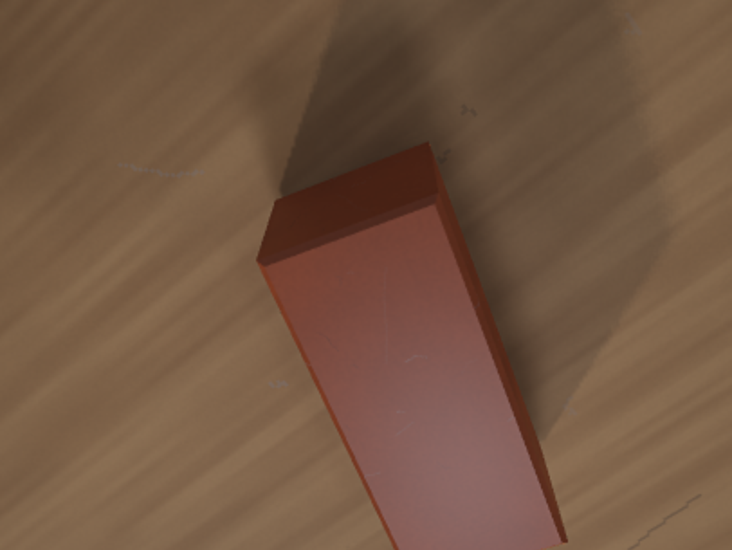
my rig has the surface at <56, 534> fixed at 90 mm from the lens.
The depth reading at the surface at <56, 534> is 90 mm.
